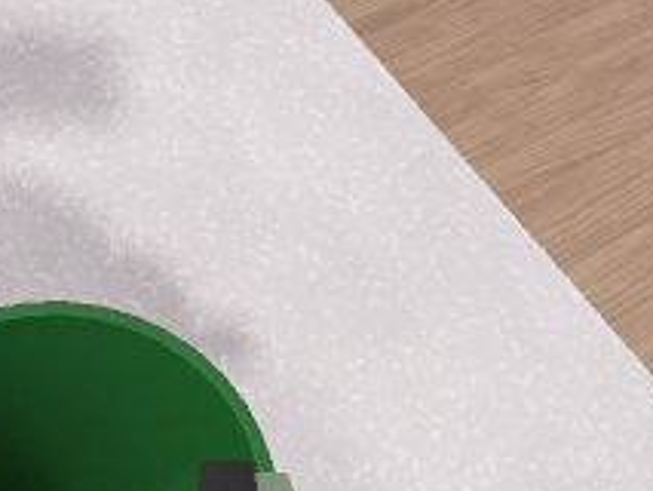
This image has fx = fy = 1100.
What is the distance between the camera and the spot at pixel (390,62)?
Maybe 147.7 centimetres.
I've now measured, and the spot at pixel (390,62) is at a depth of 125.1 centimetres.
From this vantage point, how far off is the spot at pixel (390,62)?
125.1 centimetres, going by the figure you gave.
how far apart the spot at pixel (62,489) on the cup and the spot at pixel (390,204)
Straight line: 12.4 centimetres.
